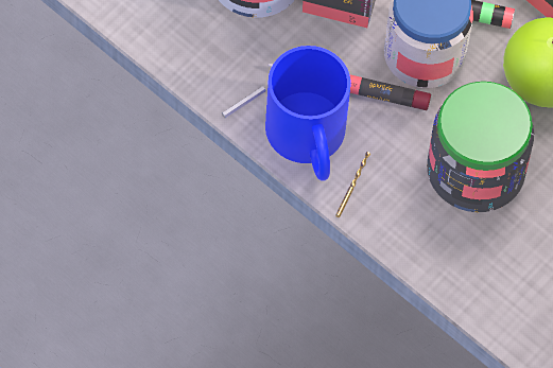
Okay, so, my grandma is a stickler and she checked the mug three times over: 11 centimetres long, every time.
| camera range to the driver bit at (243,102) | 294 centimetres |
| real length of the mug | 11 centimetres |
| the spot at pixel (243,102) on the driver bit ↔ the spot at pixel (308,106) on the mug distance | 6 centimetres |
